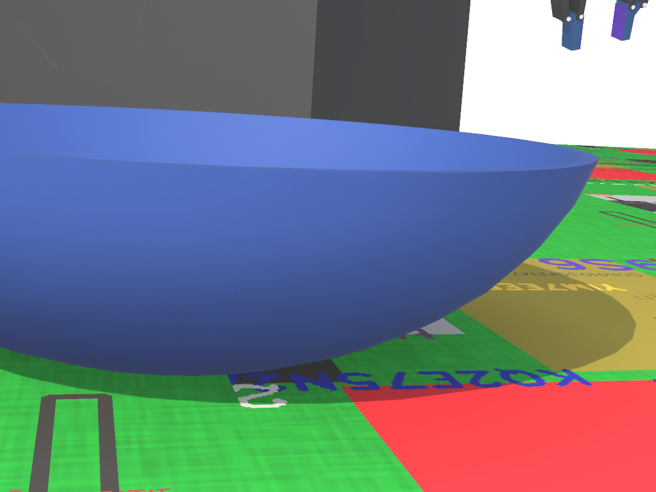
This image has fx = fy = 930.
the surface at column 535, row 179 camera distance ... 15.5 cm
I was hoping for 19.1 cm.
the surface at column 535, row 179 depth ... 15.5 cm
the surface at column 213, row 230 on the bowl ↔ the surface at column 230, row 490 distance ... 3.7 cm
